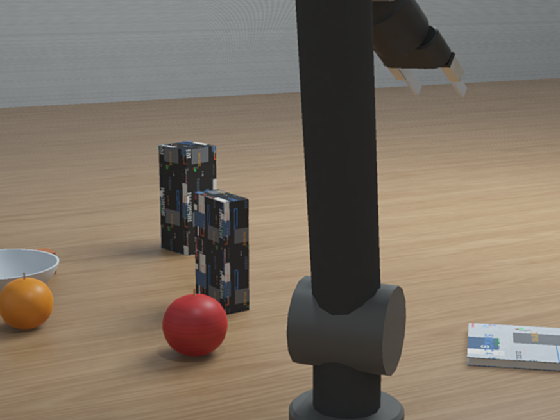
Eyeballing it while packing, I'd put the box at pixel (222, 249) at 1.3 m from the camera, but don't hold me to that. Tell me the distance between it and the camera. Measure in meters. 1.5 m
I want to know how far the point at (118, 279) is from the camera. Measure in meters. 1.7 m
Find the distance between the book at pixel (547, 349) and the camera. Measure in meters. 1.3 m
